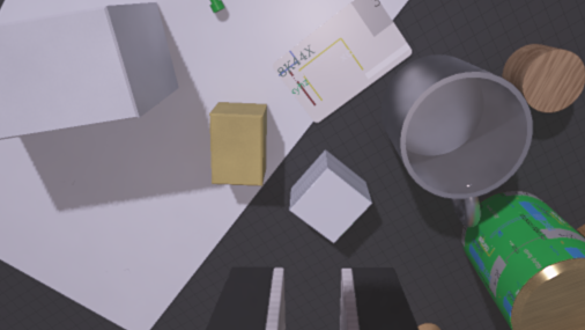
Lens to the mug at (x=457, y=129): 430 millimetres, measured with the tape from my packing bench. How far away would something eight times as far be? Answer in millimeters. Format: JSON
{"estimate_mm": 3440}
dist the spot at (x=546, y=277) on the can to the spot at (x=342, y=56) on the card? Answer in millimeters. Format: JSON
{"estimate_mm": 237}
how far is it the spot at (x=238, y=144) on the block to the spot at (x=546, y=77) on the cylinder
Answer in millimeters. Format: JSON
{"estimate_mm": 253}
